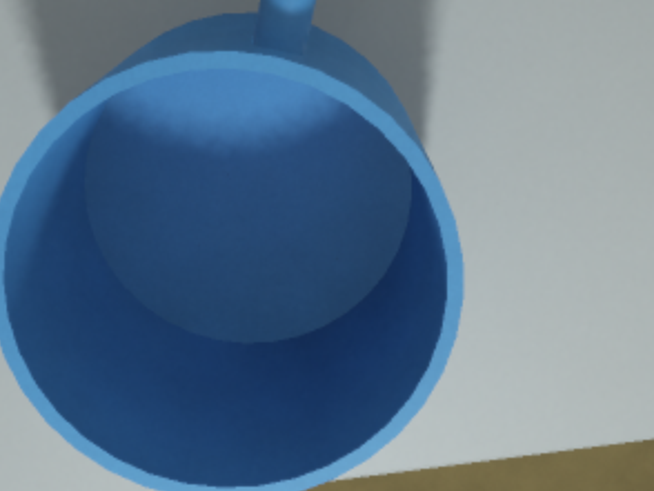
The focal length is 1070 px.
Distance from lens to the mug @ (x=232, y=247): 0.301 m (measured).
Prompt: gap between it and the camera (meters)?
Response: 0.301

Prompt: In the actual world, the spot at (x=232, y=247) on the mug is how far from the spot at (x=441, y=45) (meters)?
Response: 0.08

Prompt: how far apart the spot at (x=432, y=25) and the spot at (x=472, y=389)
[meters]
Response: 0.108

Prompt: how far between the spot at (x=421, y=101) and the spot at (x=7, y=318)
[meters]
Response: 0.129

